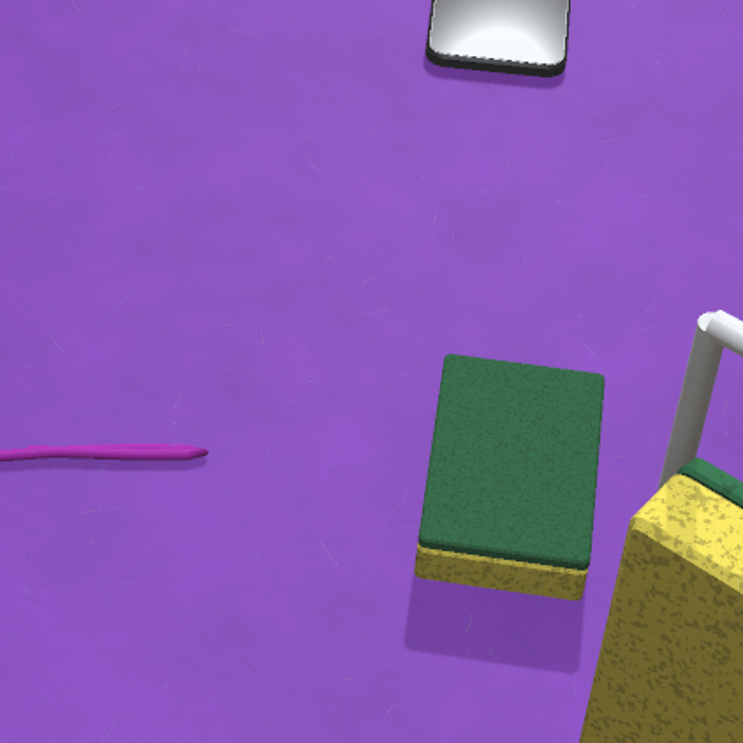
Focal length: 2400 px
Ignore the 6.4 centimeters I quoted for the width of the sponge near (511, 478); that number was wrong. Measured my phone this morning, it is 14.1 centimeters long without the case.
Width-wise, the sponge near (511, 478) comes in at 6.7 centimeters.
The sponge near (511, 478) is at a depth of 97.3 centimeters.
